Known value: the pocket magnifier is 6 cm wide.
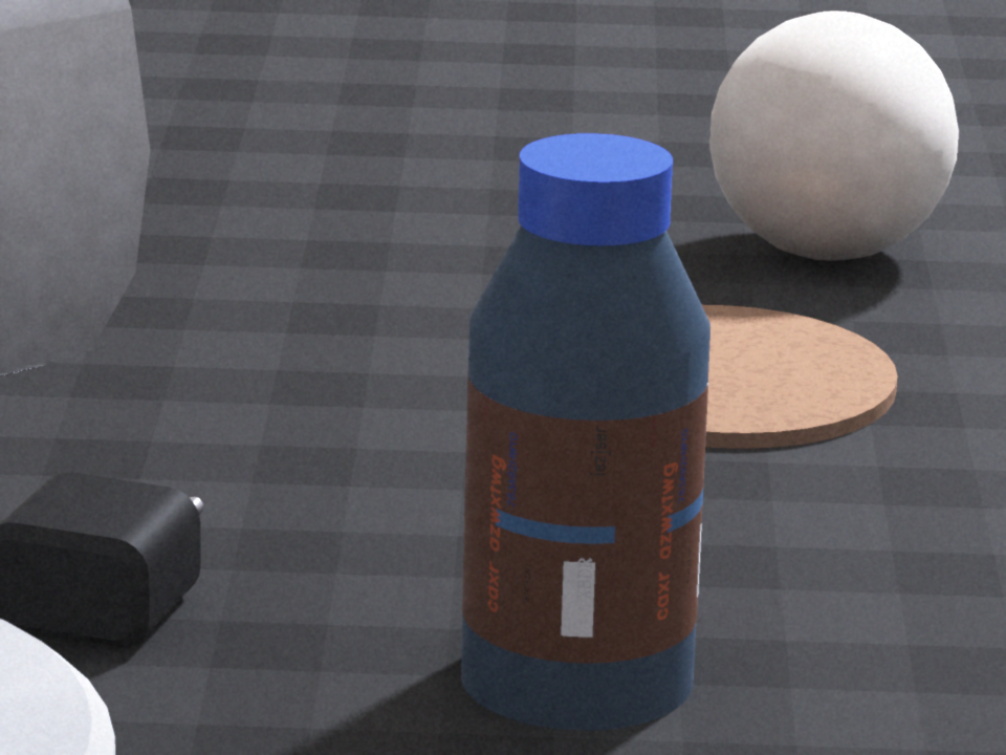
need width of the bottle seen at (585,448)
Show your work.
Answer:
Distance ≈ 74.8 cm
Edges: (466, 427), (705, 436)
Span in the image = √((705 - 466)² + (436 - 427)²) = 239 px
Focal length ≈ 3760 px
Real span = distance × span in the image / focal length = 74.8 × 239 / 3760 = 4.8 cm
